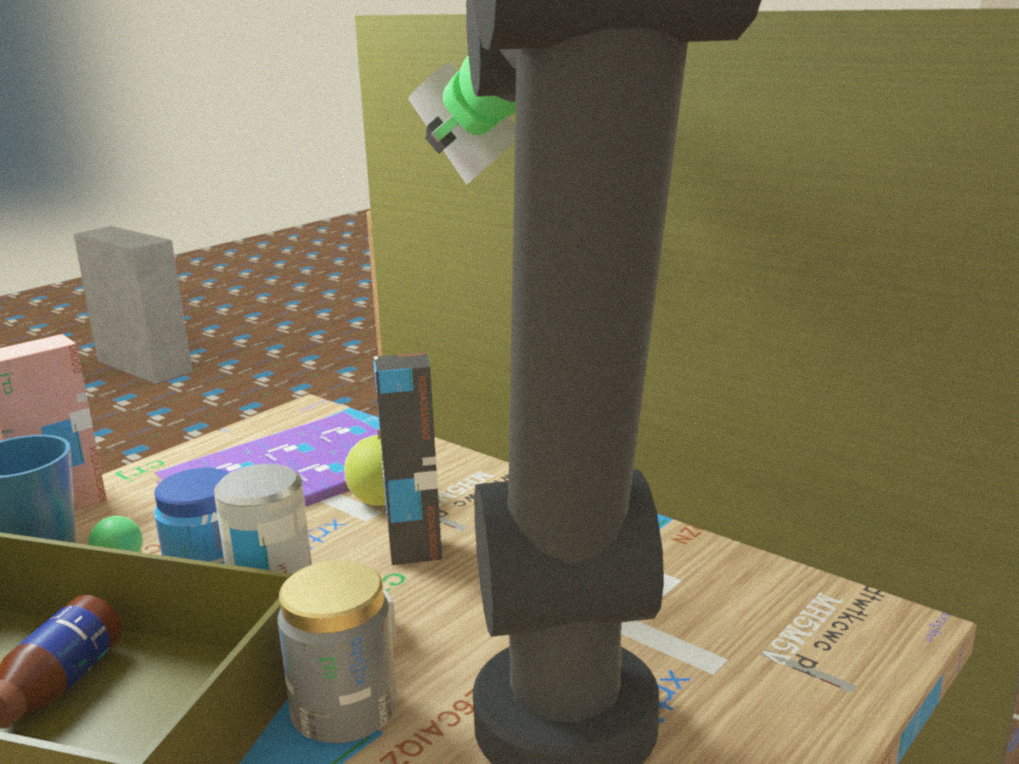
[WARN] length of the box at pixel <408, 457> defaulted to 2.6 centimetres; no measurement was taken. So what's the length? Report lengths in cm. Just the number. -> 18.7
